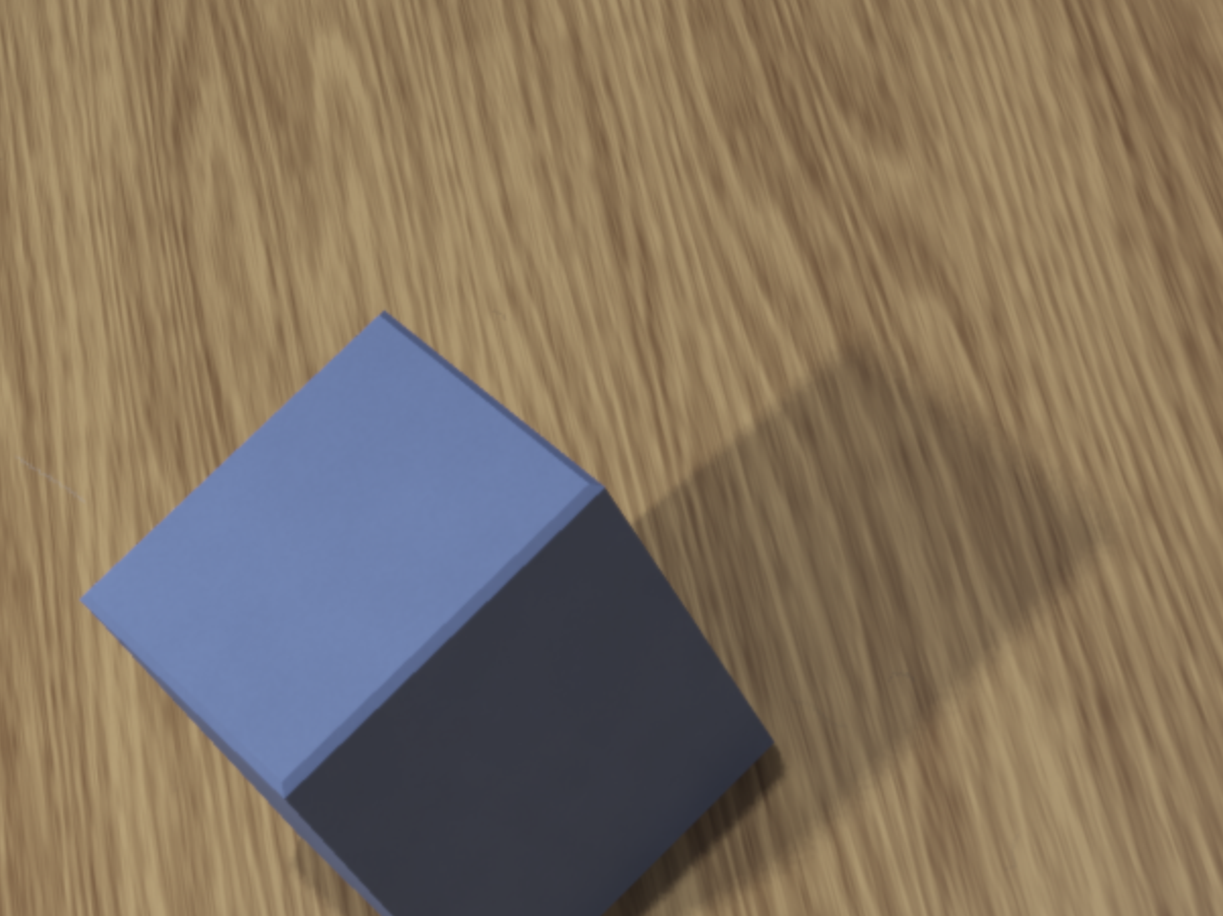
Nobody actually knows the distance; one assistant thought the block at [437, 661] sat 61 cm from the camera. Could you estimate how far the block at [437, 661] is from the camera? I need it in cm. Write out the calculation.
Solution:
Real size ~ 5.9 cm
Endpoints: (282, 815), (606, 490)
Size in pixels = sqrt((606 - 282)**2 + (815 - 490)**2) = 459 px
Focal length ~ 3510 px
Distance from the camera = focal length * real size / size in pixels = 3510 * 5.9 / 459 = 45.1 cm
